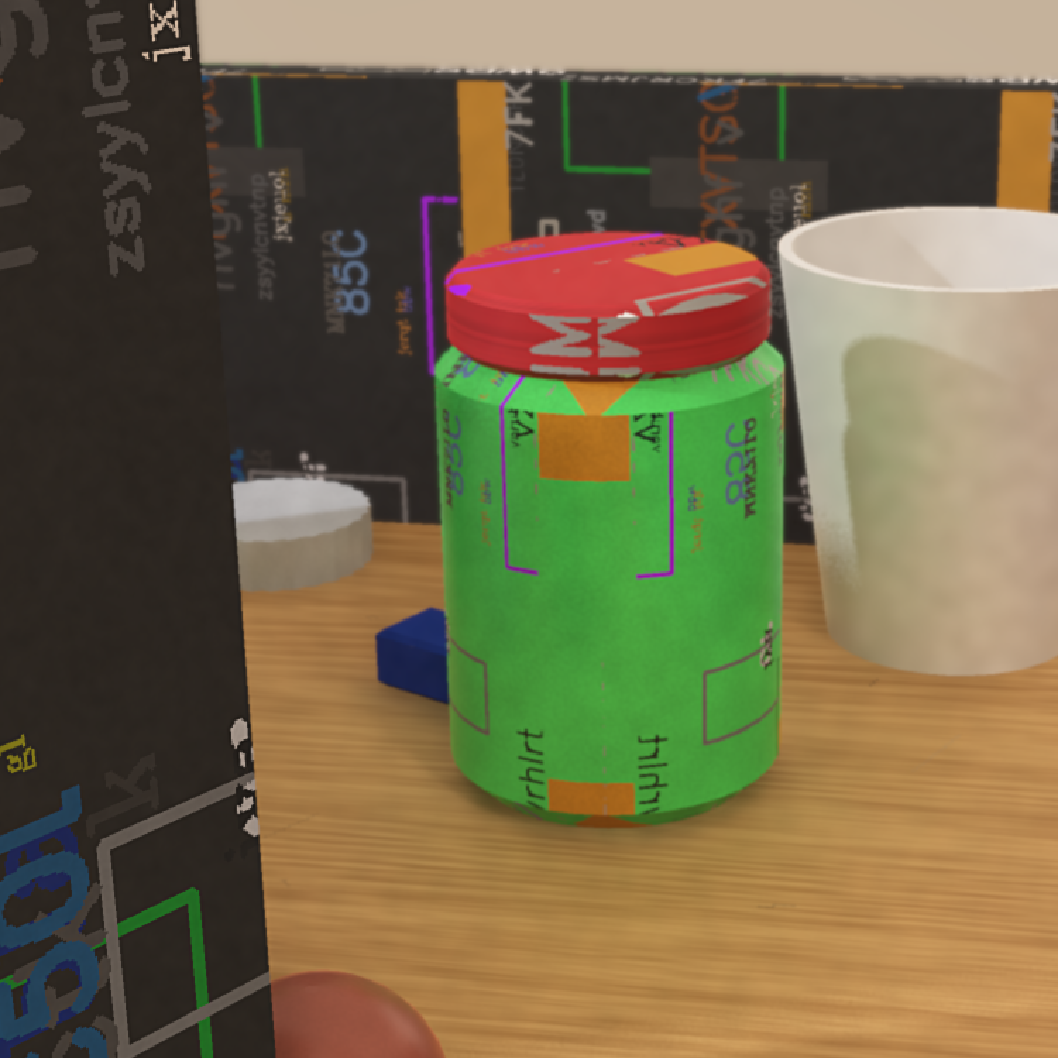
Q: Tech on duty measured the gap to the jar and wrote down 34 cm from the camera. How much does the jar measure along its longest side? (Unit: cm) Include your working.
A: Depth ≈ 34.0 cm (your figure)
Endpoints: (609, 233), (609, 827)
Size in the image = 827 - 233 = 594 px
Focal length ≈ 2350 px
Real size = depth · size in the image / focal length = 34.0 · 594 / 2350 = 8.6 cm
